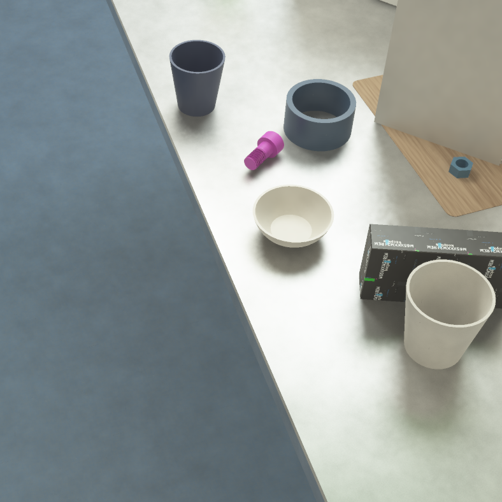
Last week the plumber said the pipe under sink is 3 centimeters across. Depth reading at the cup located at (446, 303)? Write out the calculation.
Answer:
True span ≈ 8.7 cm
Endpoints: (406, 288), (475, 336)
Span in pixels = √((475 - 406)² + (336 - 288)²) = 84 px
Focal length ≈ 940 px
Depth = focal length × true span / span in pixels = 940 × 8.7 / 84 = 97.4 cm
